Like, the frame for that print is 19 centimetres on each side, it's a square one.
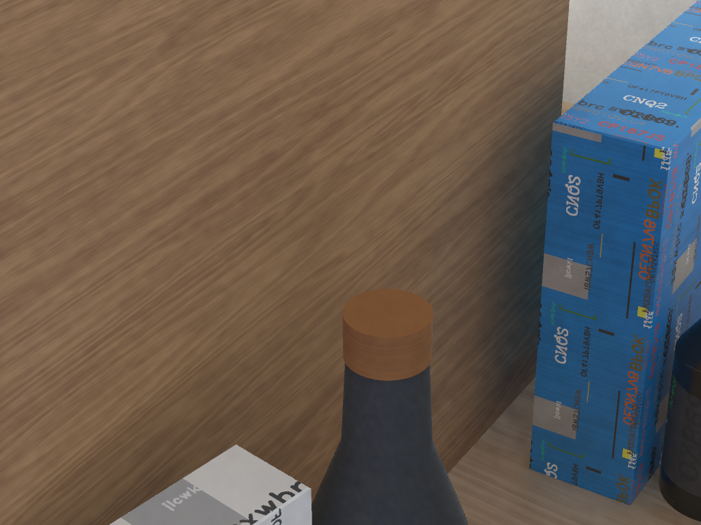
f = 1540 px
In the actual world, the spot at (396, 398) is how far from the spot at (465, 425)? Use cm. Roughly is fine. 30
